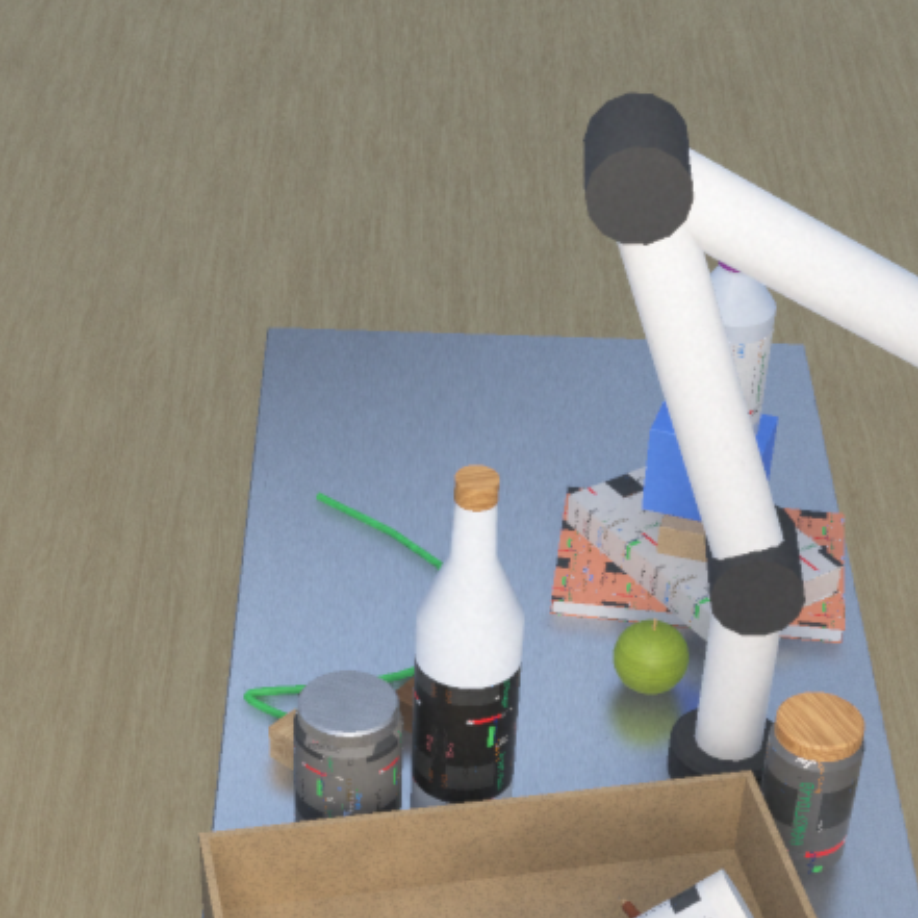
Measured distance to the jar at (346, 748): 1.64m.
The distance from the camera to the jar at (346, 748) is 1.64m.
